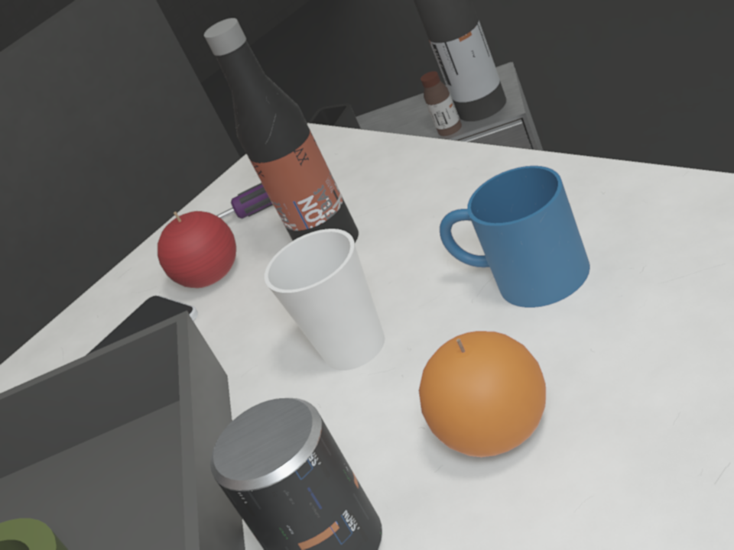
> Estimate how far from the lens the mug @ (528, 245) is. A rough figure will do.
78 centimetres.
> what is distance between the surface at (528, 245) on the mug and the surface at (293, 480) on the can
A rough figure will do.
27 centimetres.
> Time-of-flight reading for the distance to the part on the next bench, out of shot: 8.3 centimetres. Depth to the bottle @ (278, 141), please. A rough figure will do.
91 centimetres.
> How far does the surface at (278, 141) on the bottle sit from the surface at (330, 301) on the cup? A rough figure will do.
18 centimetres.
